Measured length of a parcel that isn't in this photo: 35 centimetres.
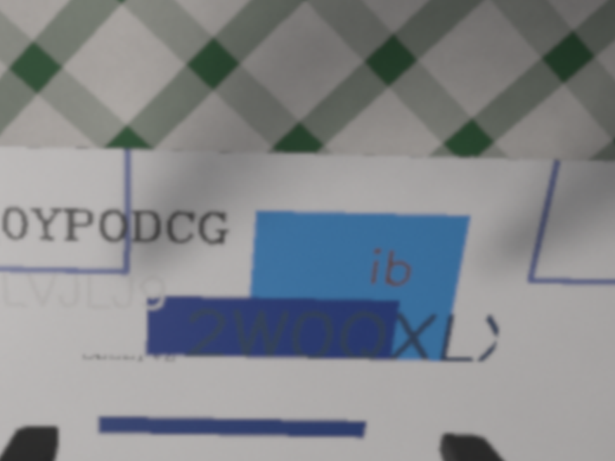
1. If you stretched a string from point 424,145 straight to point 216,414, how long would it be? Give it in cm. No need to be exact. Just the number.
7
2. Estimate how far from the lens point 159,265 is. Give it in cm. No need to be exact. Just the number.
15
